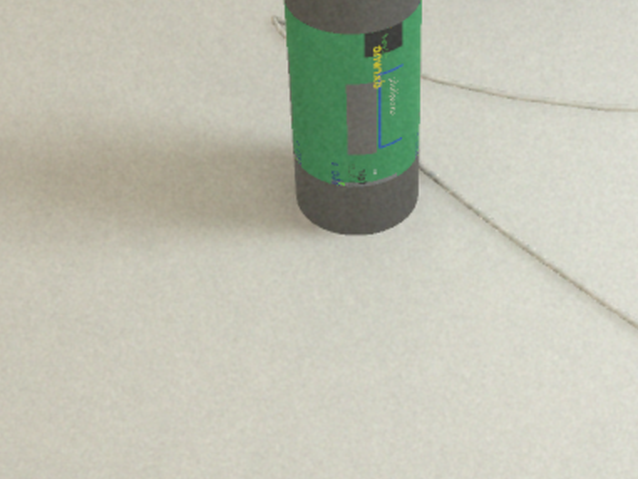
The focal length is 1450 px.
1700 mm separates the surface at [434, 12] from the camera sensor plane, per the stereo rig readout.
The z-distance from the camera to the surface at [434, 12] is 1700 mm.
